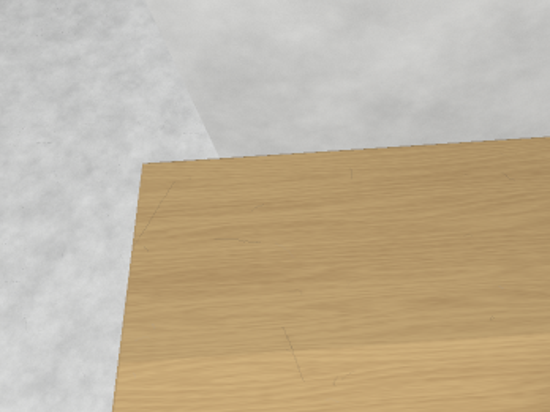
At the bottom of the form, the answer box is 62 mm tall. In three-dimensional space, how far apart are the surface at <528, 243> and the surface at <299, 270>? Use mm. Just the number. 123
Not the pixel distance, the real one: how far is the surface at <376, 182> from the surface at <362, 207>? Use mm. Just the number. 18
